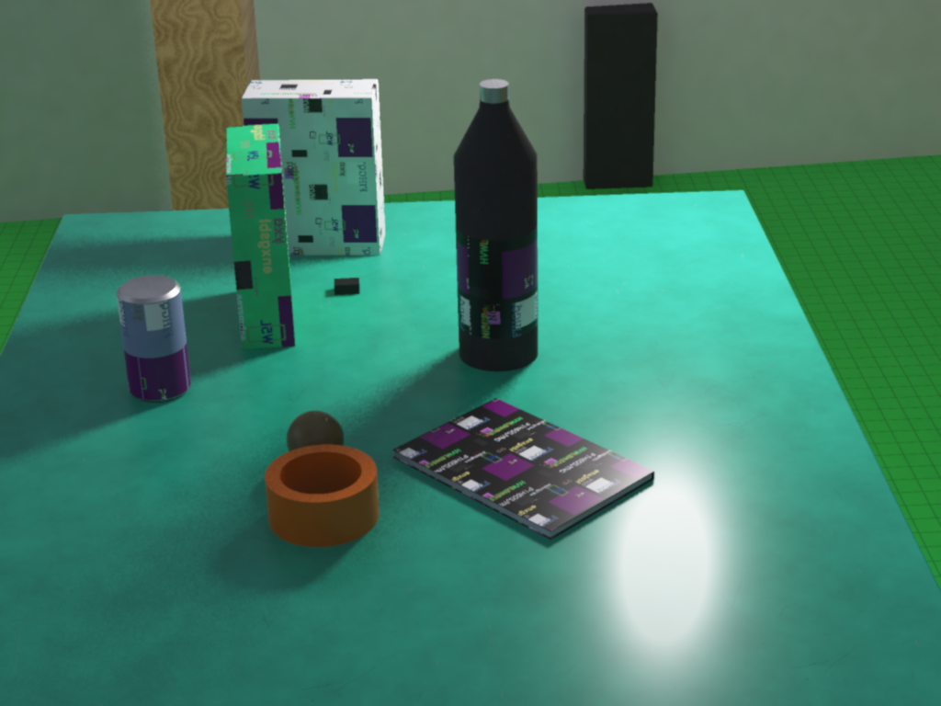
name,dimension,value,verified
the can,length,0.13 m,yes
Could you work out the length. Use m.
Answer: 0.13 m
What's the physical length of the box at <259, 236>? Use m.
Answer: 0.25 m
